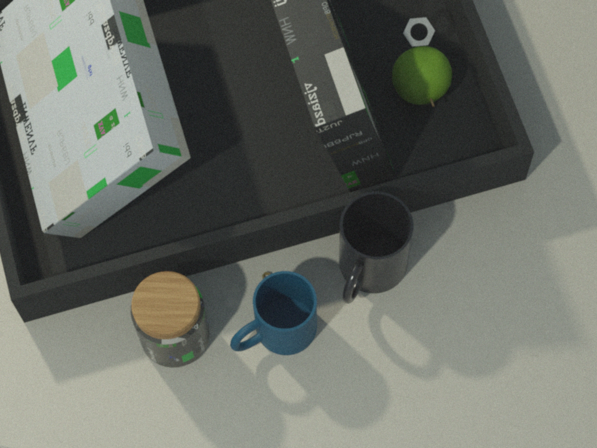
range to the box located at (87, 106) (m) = 1.6
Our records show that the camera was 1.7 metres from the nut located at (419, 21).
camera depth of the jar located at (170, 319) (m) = 1.5
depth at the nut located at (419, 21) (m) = 1.7
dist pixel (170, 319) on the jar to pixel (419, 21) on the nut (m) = 0.5
